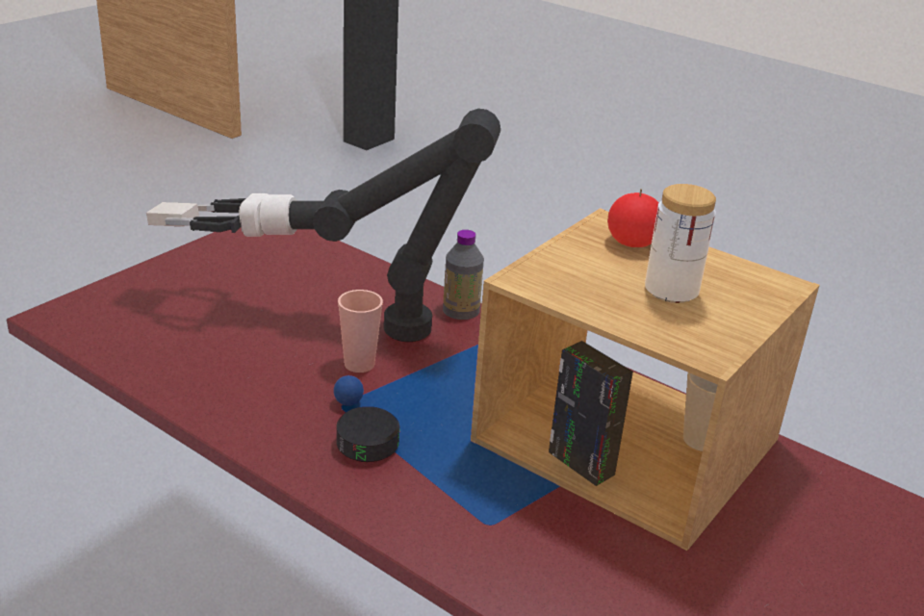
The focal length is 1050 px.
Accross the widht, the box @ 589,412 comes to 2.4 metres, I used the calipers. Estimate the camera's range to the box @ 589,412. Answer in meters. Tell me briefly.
Depth: 1.33 metres.
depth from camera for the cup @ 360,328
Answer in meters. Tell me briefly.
Looks like 1.52 metres.
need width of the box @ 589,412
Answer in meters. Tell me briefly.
I think there's been a mix-up: it looks like 0.1 metres, not 2.4 metres.
